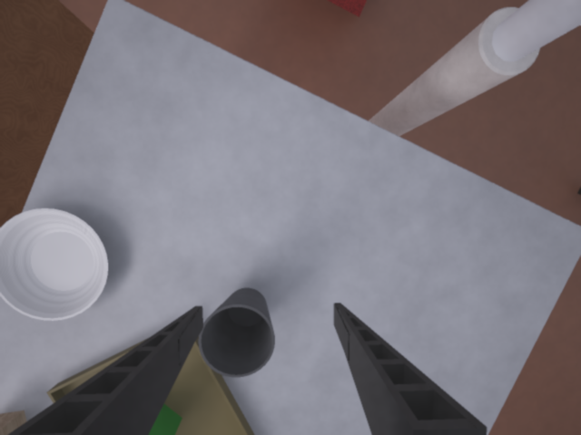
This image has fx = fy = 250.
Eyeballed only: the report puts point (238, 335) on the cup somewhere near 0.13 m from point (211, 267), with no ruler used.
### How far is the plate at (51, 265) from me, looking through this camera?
about 0.349 m

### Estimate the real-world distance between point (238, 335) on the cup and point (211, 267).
about 0.101 m

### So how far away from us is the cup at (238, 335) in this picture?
about 0.348 m

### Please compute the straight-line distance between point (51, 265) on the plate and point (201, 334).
about 0.25 m

